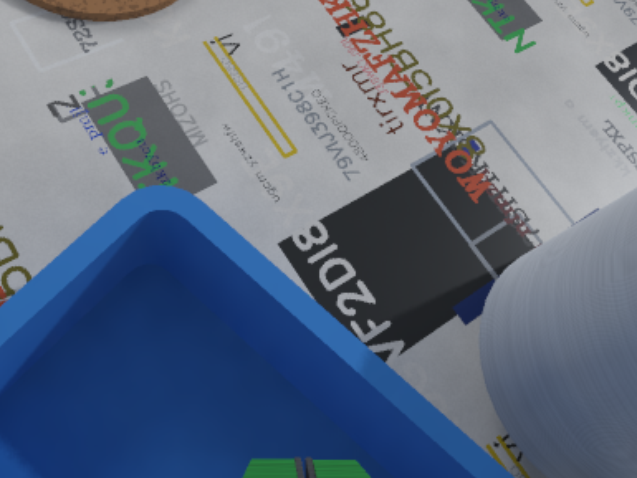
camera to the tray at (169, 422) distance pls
182 mm.

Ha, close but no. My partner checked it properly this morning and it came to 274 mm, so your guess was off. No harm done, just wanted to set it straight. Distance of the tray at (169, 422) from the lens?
274 mm.

